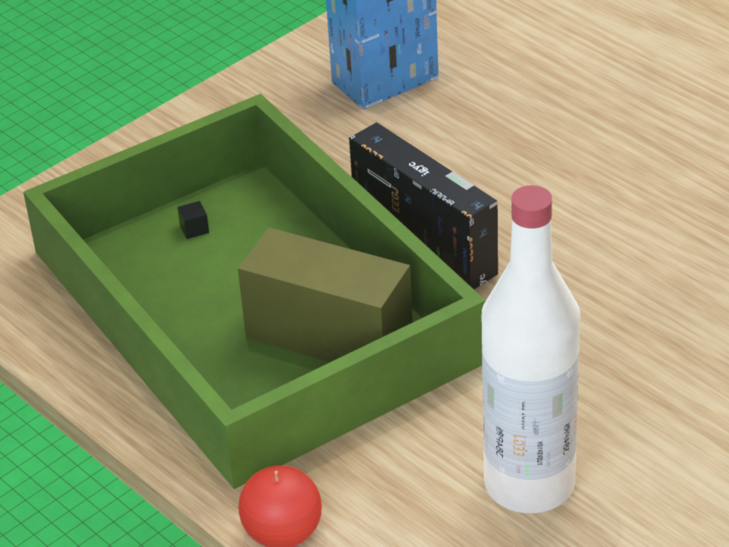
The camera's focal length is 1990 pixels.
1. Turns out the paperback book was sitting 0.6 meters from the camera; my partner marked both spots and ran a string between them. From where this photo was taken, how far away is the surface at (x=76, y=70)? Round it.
It's about 3.6 meters away.
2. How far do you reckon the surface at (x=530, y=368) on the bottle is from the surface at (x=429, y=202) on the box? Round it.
I get 0.3 meters.
